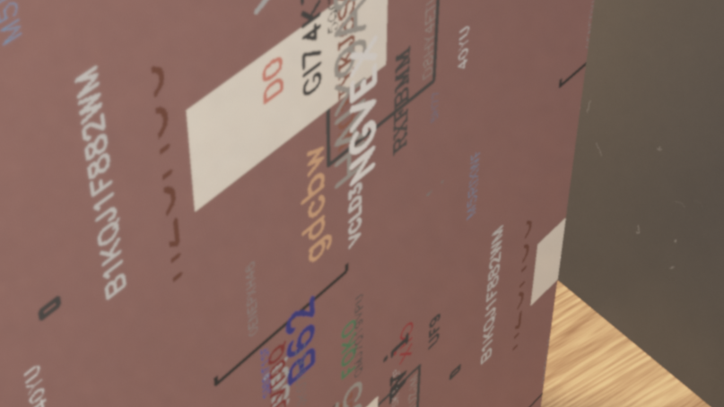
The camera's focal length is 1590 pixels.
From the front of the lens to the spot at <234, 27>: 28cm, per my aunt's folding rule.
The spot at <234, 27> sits 28cm from the camera.
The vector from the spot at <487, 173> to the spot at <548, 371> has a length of 16.3cm.
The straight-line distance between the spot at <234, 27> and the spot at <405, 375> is 15.2cm.
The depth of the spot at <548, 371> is 54cm.
